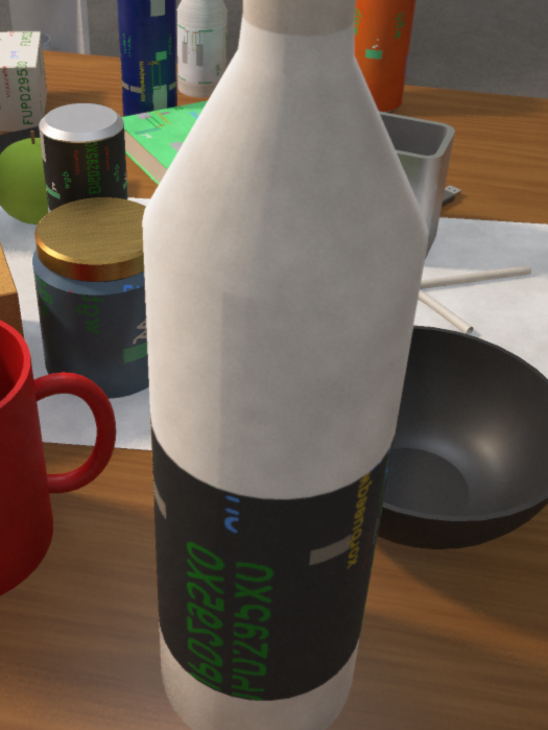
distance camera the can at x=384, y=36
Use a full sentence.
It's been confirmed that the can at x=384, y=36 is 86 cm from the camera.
The range from the camera to the can at x=384, y=36 is 86 cm.
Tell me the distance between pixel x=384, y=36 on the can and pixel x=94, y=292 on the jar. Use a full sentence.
The vector from pixel x=384, y=36 on the can to pixel x=94, y=292 on the jar has a length of 49.3 cm.
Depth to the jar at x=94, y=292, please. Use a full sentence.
Relative to the camera, the jar at x=94, y=292 sits at a depth of 50.4 cm.
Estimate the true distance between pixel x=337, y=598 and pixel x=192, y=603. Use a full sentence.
In the real scene, pixel x=337, y=598 and pixel x=192, y=603 are separated by 5.4 cm, point to point.
